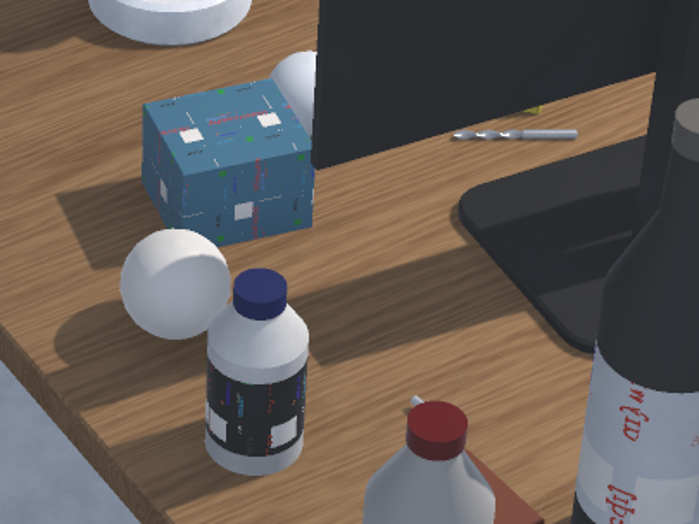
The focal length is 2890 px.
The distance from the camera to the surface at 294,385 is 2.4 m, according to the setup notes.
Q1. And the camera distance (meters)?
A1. 2.4 m.

